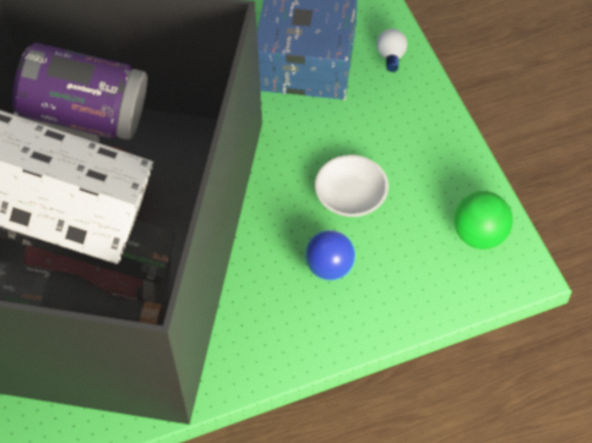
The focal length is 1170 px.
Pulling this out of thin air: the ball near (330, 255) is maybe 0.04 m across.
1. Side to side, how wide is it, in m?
That'd be about 0.05 m.
